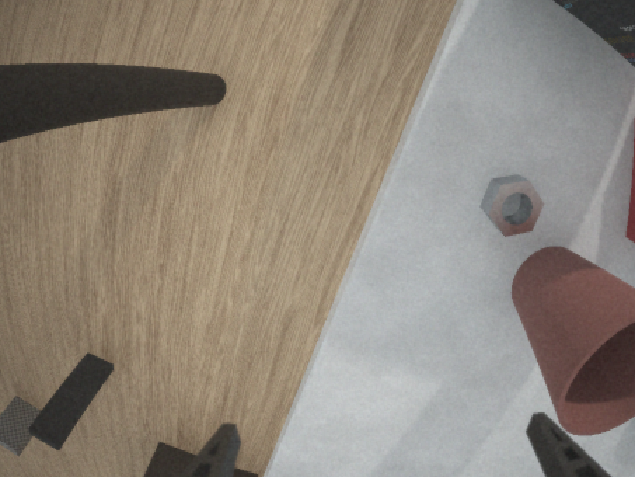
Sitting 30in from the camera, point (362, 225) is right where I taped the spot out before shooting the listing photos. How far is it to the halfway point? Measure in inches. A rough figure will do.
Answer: That would be 15in.
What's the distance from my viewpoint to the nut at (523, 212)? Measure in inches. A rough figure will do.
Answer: The depth is 6in.
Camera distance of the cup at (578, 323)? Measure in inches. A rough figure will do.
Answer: 4in.
